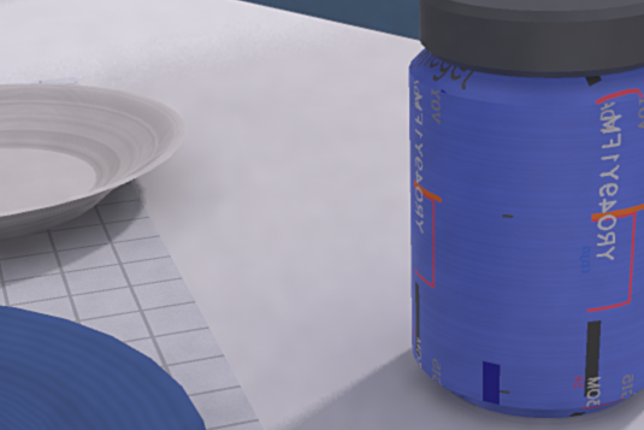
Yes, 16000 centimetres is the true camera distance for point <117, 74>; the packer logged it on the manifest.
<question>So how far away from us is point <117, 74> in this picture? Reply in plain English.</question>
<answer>16000 centimetres can't be right. It looks like about 63.6 centimetres.</answer>
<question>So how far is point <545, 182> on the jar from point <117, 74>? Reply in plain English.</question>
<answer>~37.8 centimetres</answer>
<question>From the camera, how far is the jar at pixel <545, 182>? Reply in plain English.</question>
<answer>29.4 centimetres, roughly.</answer>
